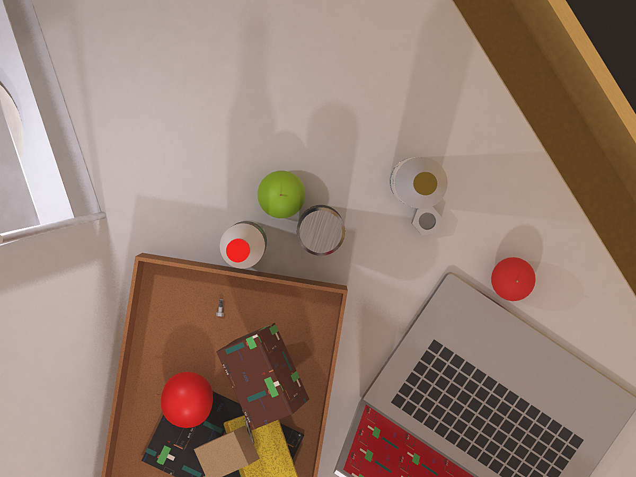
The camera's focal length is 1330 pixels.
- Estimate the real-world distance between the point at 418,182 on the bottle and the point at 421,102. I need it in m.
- 0.25 meters
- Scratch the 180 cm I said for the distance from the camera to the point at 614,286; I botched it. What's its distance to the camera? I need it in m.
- 1.93 meters
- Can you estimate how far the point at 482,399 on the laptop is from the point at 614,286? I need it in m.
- 0.25 meters
